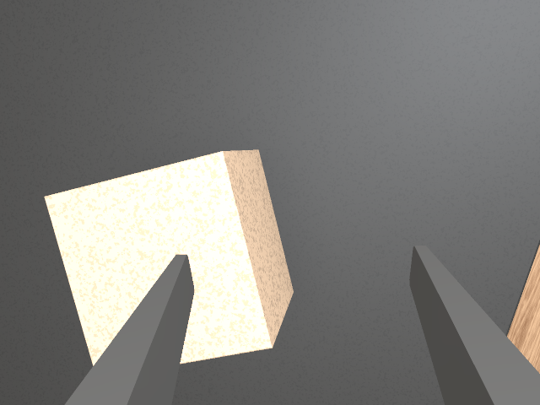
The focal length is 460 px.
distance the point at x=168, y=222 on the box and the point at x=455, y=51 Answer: about 0.218 m
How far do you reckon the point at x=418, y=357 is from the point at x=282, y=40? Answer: about 0.249 m
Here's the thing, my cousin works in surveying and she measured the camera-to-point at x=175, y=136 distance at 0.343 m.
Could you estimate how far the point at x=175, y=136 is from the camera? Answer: 0.343 m
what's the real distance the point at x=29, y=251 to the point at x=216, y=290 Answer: about 0.21 m
